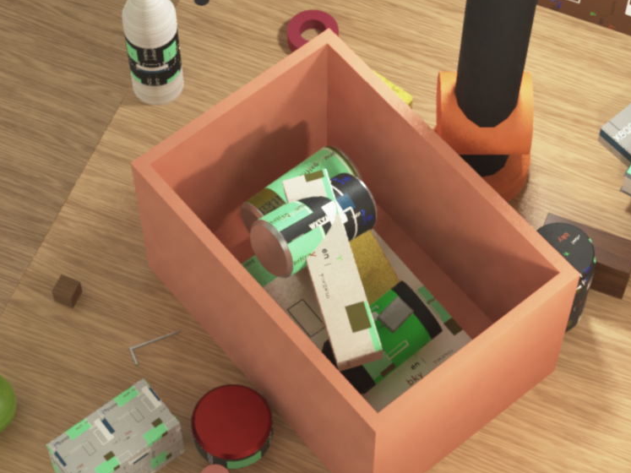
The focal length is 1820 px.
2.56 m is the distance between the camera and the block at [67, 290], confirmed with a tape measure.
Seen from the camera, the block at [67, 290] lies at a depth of 2.56 m.
